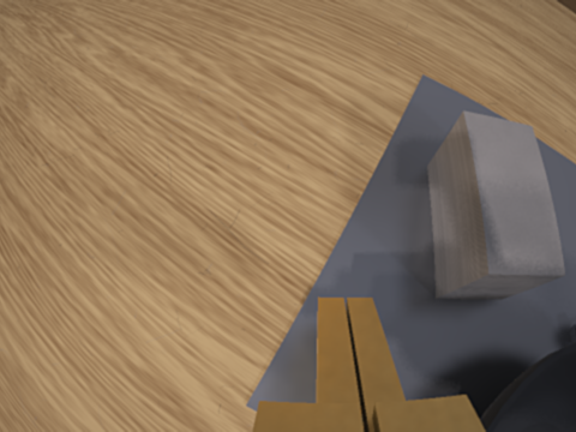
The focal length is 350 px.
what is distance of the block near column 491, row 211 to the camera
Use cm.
12.6

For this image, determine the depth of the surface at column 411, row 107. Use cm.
21.4

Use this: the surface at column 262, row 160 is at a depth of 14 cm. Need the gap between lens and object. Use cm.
14

